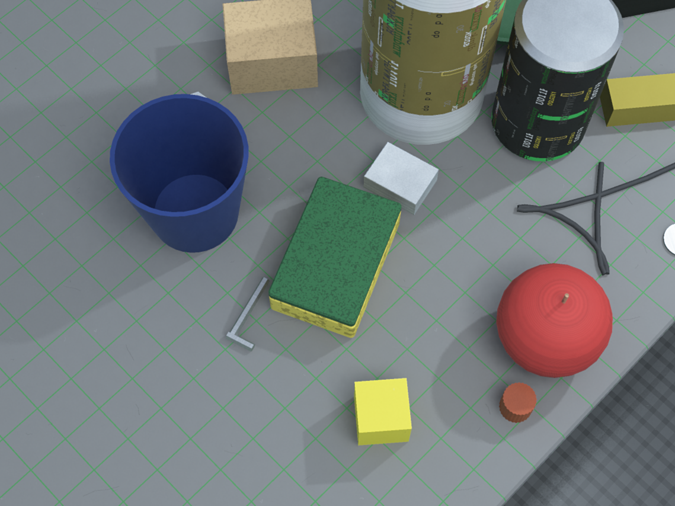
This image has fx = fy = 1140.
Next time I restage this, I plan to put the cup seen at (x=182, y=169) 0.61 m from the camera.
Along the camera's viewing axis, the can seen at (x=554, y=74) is 0.684 m out.
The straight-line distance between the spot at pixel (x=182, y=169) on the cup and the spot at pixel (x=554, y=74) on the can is 0.255 m.
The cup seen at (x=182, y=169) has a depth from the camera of 0.772 m.
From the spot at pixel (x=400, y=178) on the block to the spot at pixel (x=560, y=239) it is 0.115 m.
